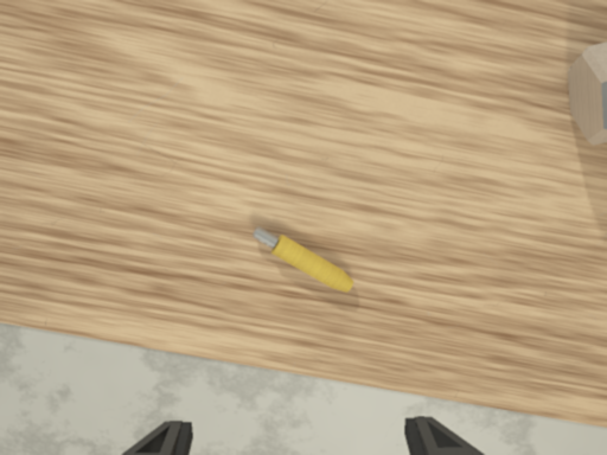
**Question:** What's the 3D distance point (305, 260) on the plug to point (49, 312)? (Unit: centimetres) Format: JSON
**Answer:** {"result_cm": 12.2}

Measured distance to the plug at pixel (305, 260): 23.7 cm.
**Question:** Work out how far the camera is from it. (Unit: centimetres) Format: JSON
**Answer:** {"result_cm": 23.7}

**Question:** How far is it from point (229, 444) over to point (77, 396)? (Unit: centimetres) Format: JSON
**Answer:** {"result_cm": 8}

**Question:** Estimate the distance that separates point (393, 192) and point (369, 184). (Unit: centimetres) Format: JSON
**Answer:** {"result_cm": 1.1}

